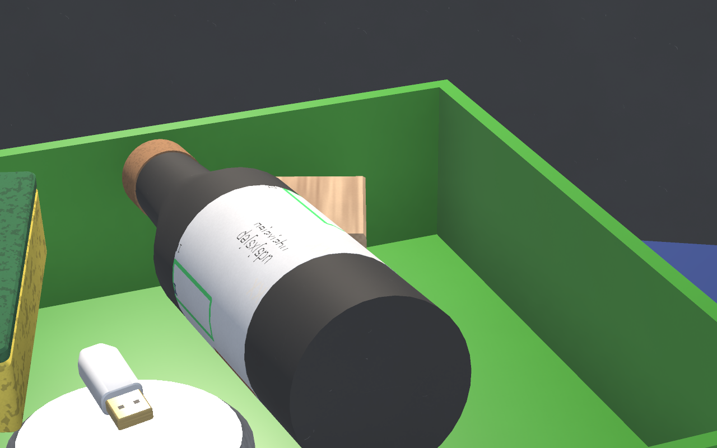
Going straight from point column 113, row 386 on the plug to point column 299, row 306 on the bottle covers 108 millimetres.
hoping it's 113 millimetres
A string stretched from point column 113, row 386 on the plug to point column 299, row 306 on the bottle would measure 108 millimetres.
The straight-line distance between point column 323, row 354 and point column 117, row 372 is 124 millimetres.
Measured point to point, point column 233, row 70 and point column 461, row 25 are 139 millimetres apart.
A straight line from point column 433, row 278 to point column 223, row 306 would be 221 millimetres long.
